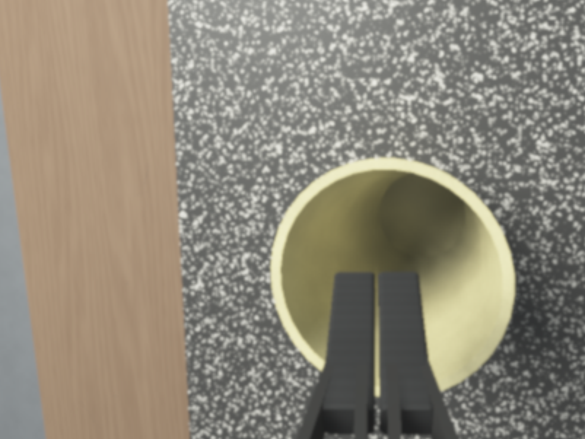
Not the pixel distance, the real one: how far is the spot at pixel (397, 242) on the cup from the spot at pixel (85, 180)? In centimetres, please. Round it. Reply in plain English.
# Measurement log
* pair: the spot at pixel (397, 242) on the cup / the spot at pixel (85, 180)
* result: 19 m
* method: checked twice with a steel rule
19 m can't be right. It looks like about 19 centimetres.
